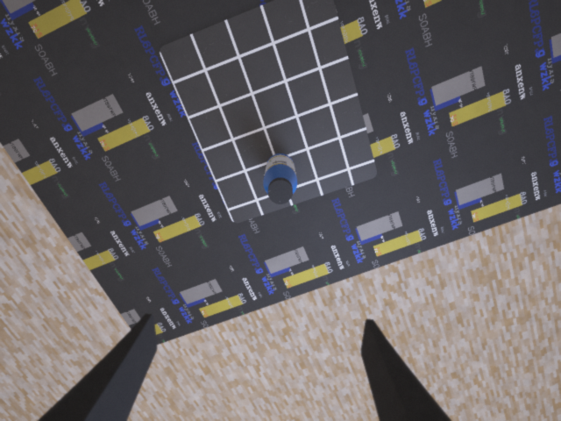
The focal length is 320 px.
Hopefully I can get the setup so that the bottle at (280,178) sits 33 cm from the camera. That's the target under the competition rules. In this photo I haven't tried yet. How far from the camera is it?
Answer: 38.2 cm.
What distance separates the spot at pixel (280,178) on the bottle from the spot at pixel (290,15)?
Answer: 23.7 cm.
